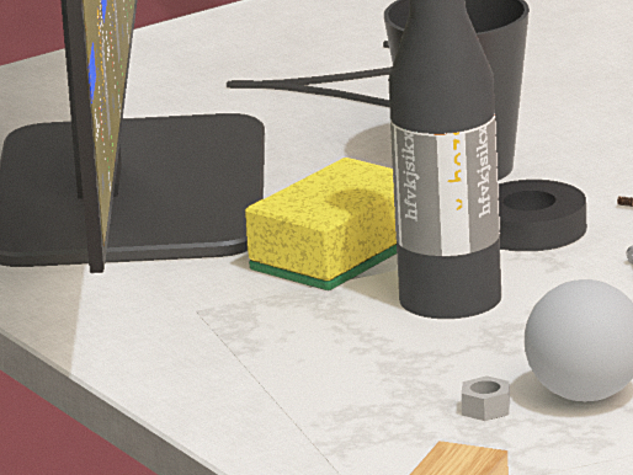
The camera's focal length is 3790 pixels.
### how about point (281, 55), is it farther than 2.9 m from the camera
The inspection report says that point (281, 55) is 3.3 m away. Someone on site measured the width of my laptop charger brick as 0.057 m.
Yes

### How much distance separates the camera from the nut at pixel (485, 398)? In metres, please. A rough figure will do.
2.6 m

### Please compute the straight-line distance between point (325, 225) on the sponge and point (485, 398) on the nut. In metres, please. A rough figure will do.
0.3 m

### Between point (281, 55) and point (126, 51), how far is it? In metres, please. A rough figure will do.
0.3 m

